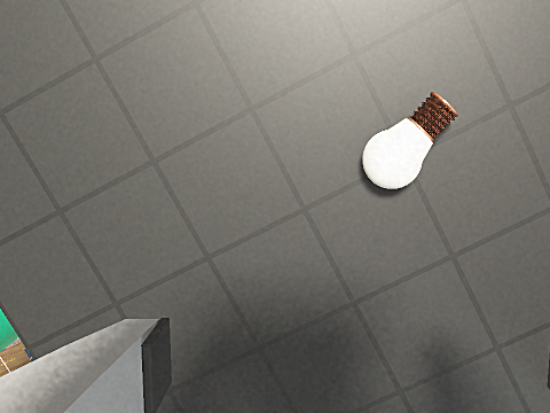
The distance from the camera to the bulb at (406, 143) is 206 mm.
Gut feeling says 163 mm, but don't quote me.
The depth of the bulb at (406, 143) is 206 mm.
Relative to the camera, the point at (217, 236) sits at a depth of 240 mm.
